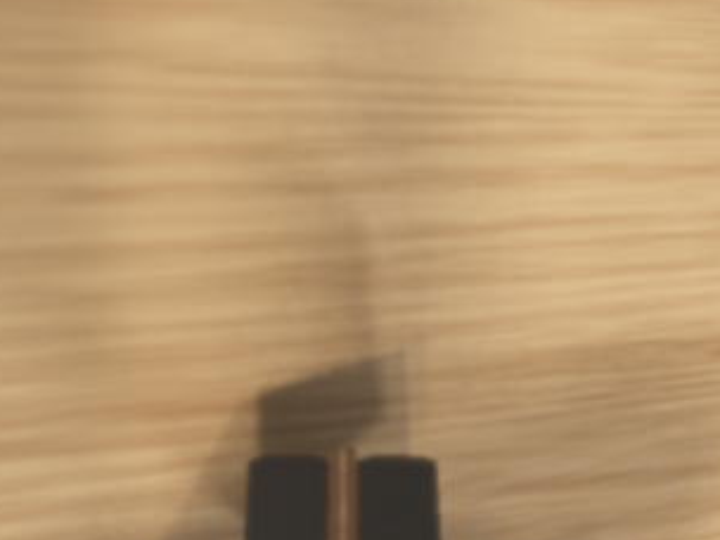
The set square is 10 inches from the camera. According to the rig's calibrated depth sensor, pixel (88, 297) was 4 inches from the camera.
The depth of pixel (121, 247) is 4 inches.
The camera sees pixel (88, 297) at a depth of 4 inches.
